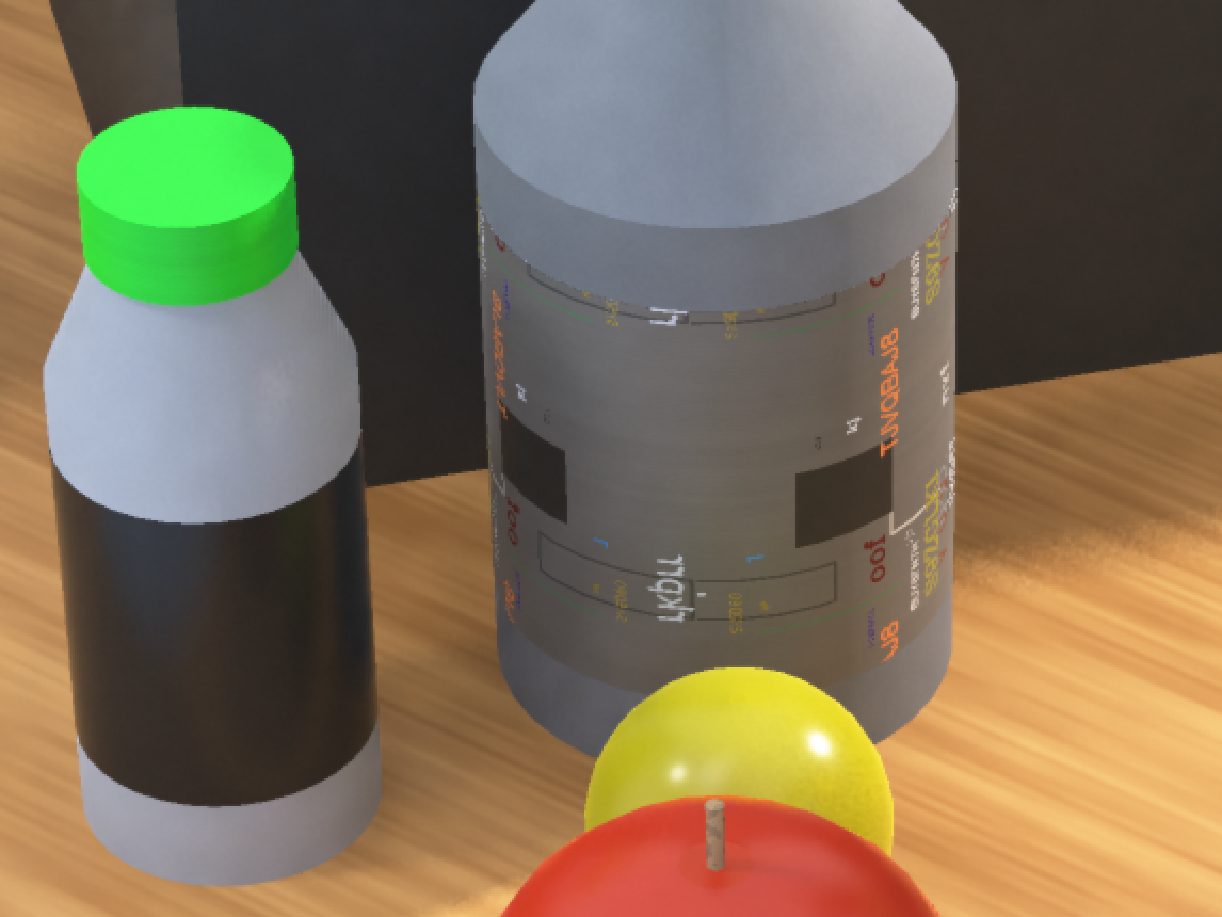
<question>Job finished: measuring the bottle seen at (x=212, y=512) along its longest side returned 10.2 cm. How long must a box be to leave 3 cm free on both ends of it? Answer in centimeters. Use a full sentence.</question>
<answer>It works out to 16.2 cm.</answer>
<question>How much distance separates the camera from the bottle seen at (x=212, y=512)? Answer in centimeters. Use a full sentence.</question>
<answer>Along the camera's viewing axis, the bottle seen at (x=212, y=512) is 84.9 cm out.</answer>
